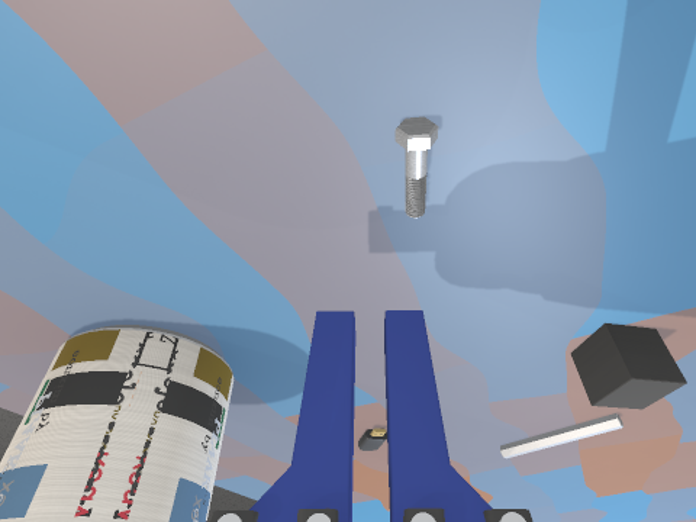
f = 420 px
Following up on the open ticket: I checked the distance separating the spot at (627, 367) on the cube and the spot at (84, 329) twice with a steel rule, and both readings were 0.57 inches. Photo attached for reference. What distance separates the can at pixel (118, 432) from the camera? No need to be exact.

Approximately 6 inches

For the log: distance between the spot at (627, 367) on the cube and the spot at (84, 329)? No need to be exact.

I think there's been a mix-up: it looks like 9 inches, not 0.57 inches.

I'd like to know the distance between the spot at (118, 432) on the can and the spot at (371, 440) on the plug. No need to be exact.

Approximately 6 inches

